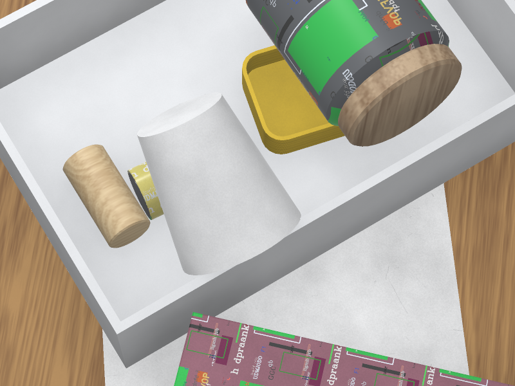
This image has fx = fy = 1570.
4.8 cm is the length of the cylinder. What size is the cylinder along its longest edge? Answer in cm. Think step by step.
True span ≈ 4.8 cm (as stated)
There's nothing to calculate: the length is 4.8 cm.
